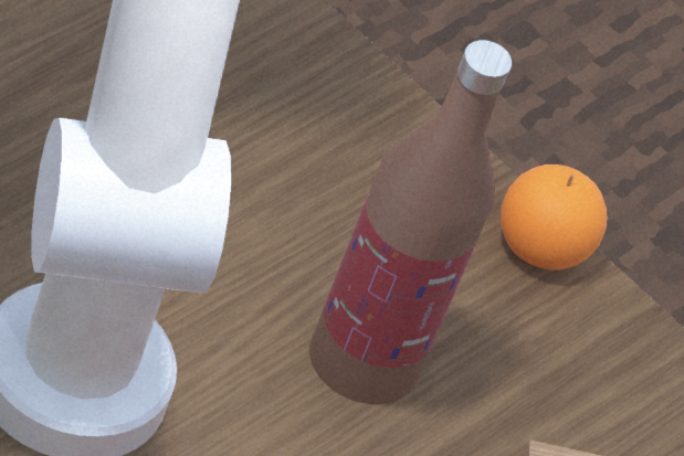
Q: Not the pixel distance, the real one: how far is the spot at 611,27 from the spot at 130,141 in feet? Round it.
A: My estimate is 6 feet.
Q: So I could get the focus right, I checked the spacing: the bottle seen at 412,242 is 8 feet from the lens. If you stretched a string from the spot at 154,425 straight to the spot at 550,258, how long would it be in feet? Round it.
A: It comes to 1 foot.
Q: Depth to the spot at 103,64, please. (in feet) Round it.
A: 8 feet.
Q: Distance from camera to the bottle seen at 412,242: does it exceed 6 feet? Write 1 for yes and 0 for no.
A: 1
